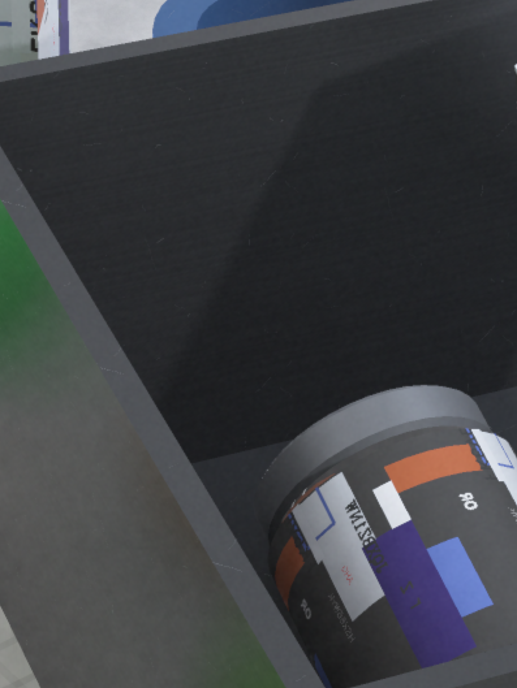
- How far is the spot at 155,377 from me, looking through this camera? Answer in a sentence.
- The camera is 100.4cm from the spot at 155,377.
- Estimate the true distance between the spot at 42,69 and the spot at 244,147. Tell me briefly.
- Looks like 7.8cm.
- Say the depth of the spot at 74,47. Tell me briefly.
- About 296.1cm from the camera.
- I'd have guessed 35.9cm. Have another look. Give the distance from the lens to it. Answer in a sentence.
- I'd estimate 296.1cm.
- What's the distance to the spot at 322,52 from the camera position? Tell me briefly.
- Approximately 95.3cm.
